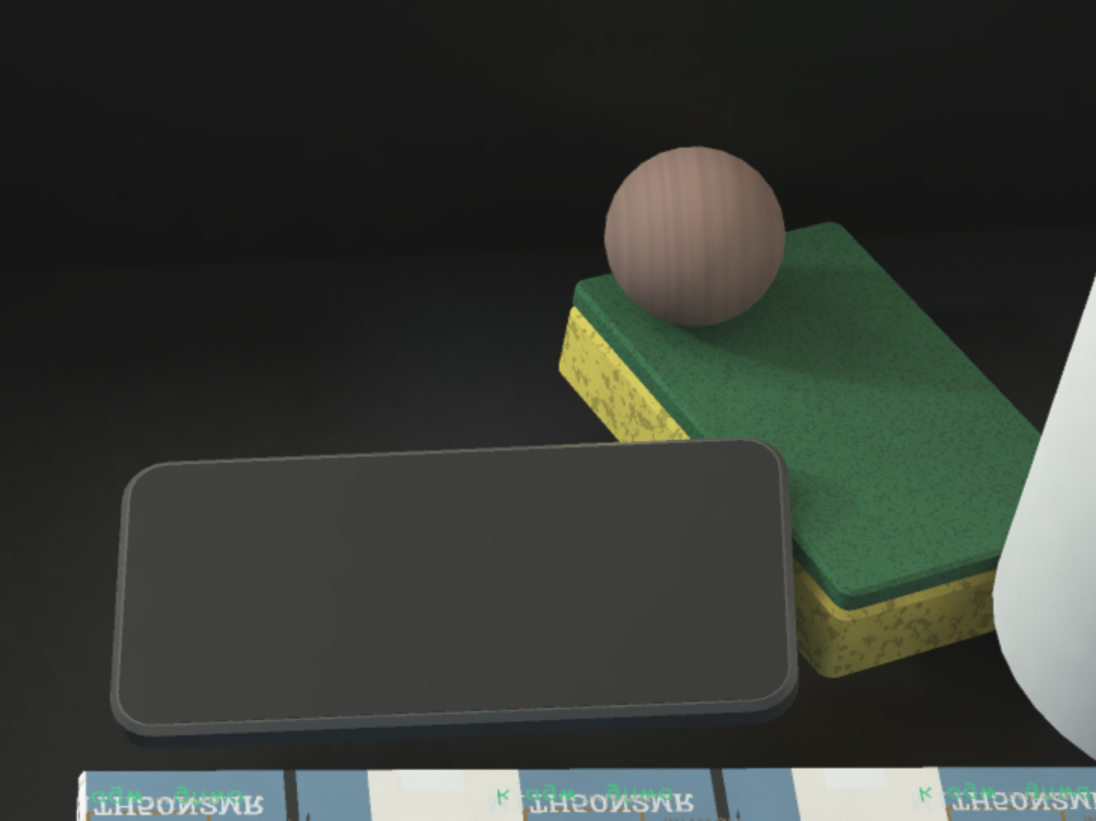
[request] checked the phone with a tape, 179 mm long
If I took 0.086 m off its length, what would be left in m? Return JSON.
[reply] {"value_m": 0.093}
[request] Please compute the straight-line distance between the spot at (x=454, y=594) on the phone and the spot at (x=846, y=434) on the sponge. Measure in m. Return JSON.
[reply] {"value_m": 0.125}
